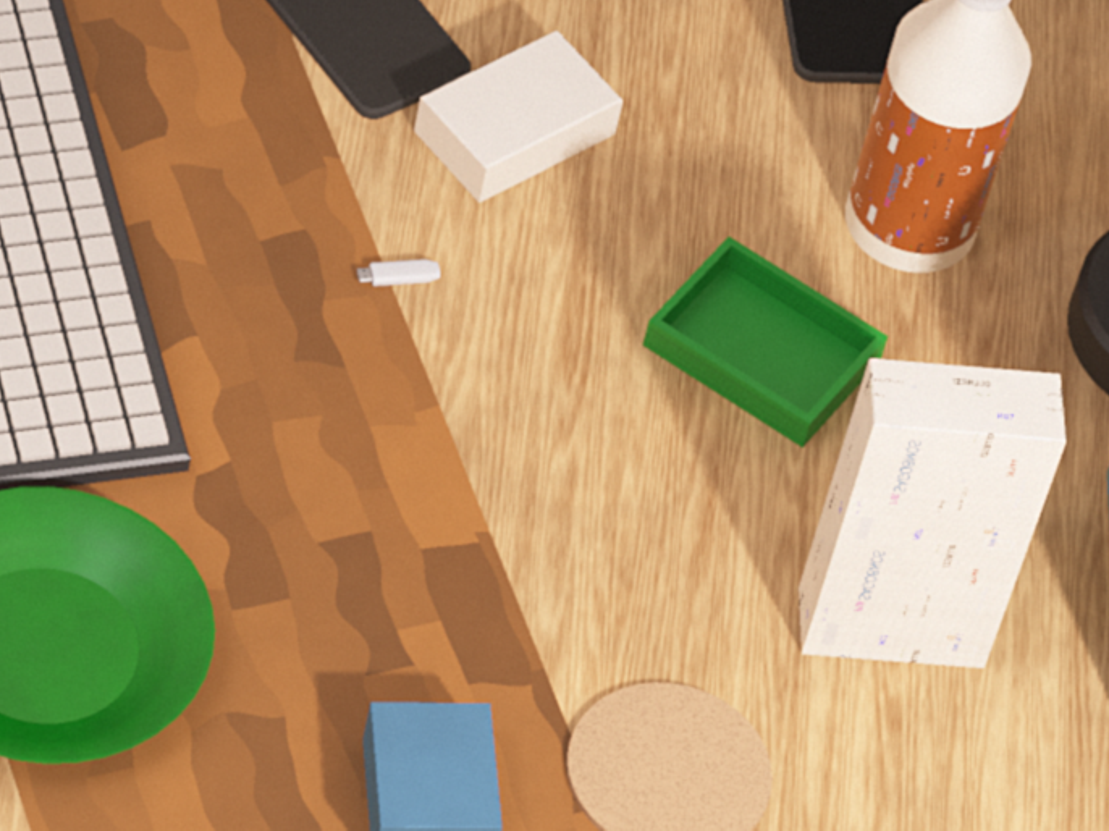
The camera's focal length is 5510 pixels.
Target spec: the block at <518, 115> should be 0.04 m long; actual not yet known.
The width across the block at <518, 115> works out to 0.06 m.
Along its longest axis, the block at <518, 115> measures 0.1 m.
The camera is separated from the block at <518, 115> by 2.84 m.
